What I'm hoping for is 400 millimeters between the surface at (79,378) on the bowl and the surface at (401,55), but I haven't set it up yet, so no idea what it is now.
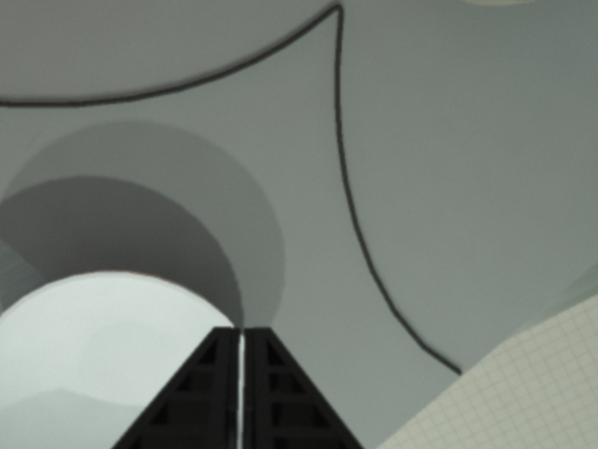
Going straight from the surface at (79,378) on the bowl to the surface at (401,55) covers 305 millimeters.
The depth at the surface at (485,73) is 384 millimeters.
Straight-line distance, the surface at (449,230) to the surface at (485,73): 104 millimeters.
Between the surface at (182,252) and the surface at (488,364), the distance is 1075 millimeters.
